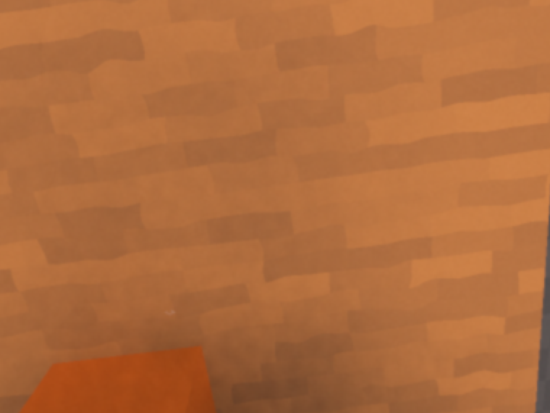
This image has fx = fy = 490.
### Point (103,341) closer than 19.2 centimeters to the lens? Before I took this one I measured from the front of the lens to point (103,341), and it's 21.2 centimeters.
no

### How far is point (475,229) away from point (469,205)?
1.1 centimeters

